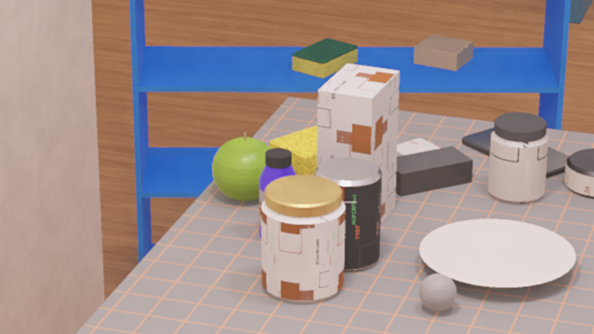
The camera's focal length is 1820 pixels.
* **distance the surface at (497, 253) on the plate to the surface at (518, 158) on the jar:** 0.5 ft
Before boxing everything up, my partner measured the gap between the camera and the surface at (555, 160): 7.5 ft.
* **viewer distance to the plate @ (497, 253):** 6.7 ft
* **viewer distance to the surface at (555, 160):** 7.5 ft
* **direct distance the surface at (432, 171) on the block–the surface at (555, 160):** 0.6 ft
